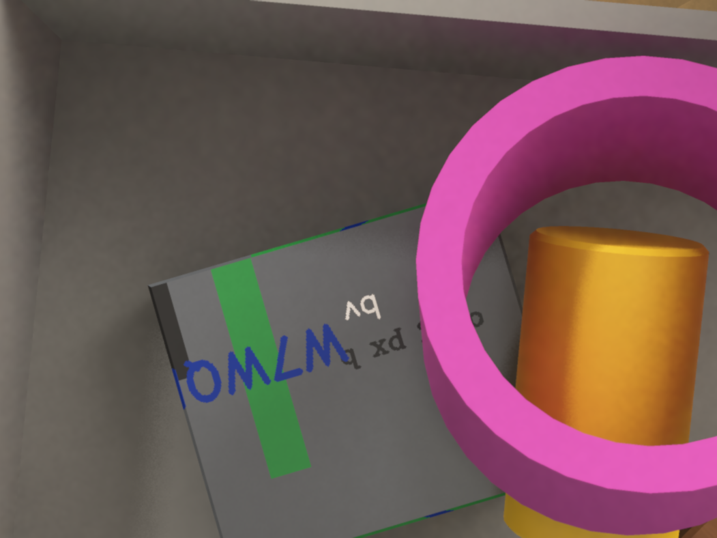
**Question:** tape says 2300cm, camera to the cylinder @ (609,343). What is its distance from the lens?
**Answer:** Roughly 36.3cm. The 2300cm figure must have the wrong number or unit.

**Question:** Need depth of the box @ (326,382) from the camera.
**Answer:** 41.2cm.

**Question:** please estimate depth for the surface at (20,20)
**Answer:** 39.6cm.

